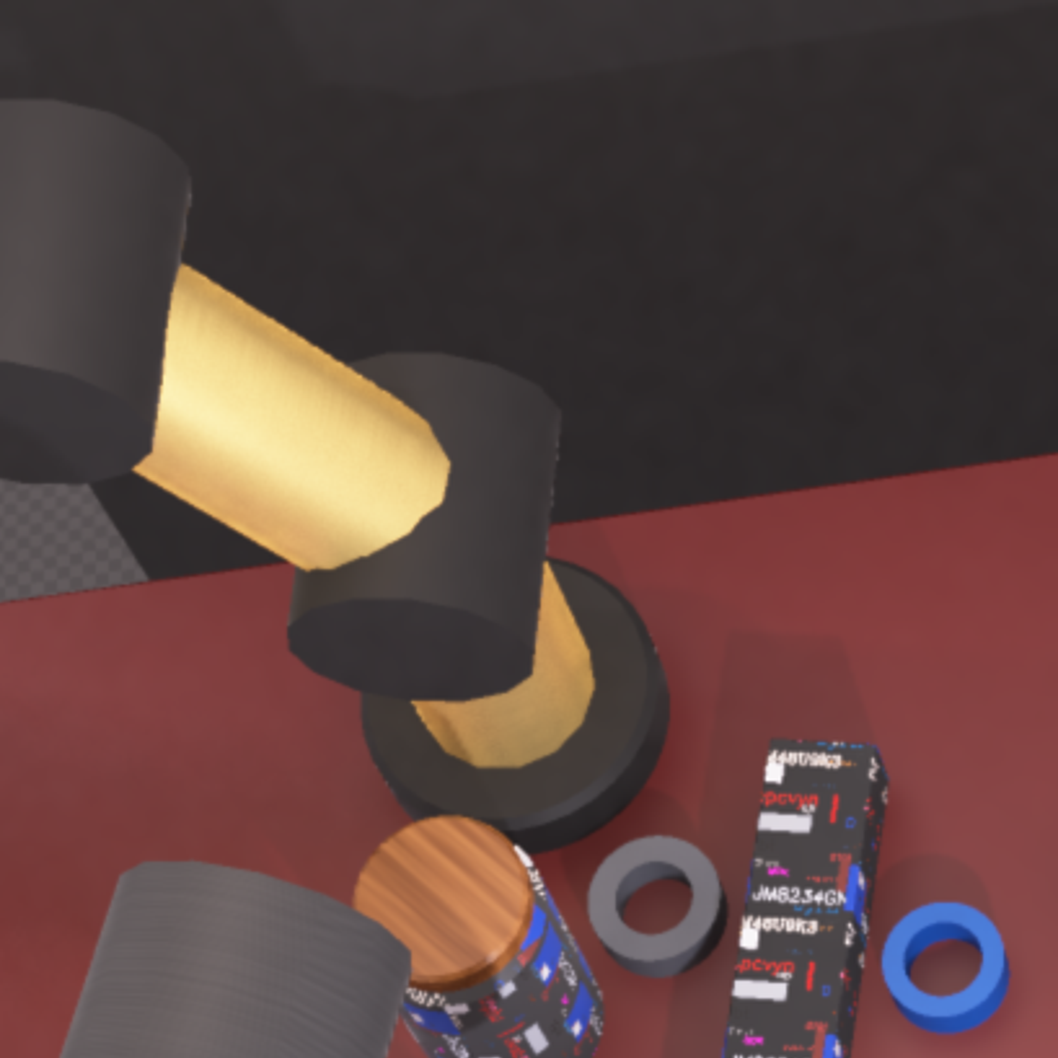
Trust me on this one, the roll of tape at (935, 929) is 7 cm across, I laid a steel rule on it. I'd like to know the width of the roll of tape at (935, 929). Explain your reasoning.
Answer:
True span ≈ 7.0 cm (your figure)
There's nothing to calculate: the width is 7.0 cm.
